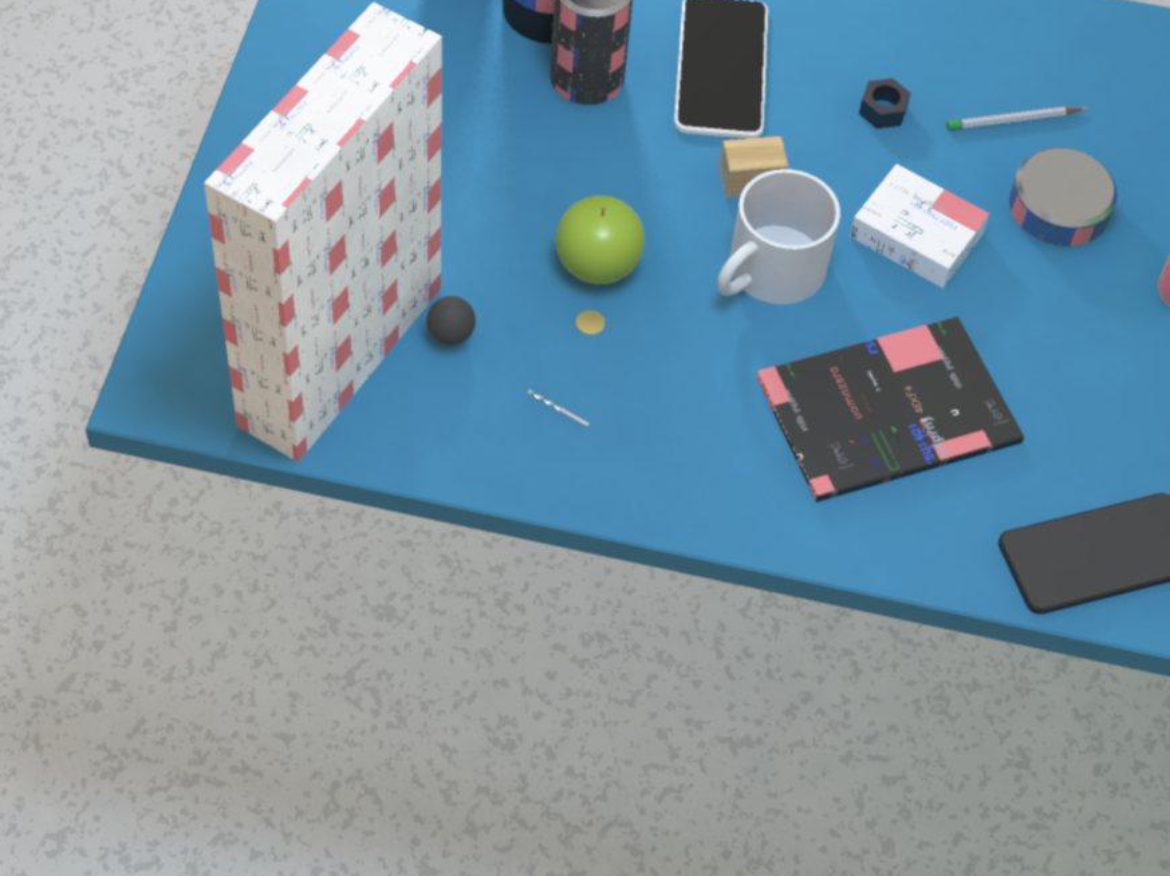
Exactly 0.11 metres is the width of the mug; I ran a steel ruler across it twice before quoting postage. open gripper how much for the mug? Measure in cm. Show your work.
Actual span ≈ 11.0 cm (as stated)
Answer: 11.0 cm
